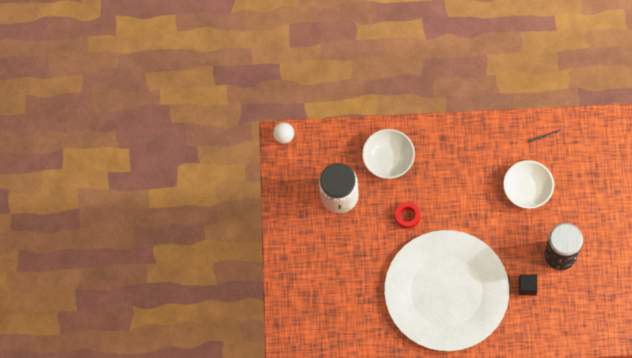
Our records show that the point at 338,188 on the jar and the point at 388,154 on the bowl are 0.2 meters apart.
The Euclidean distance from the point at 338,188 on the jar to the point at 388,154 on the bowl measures 0.2 meters.
